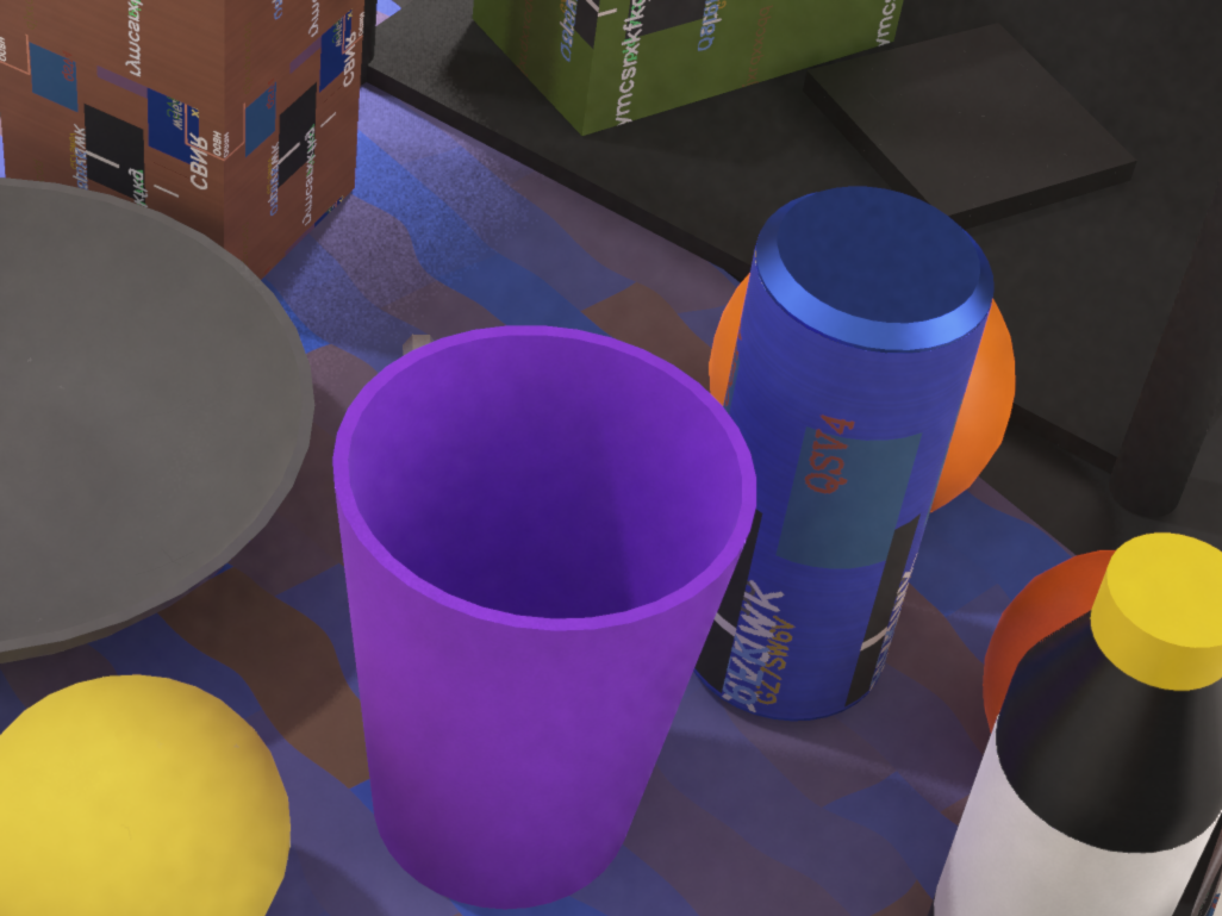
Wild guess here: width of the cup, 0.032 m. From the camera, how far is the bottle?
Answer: 0.493 m
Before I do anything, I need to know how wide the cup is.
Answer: 0.079 m
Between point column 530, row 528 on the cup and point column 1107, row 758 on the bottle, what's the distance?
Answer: 0.15 m
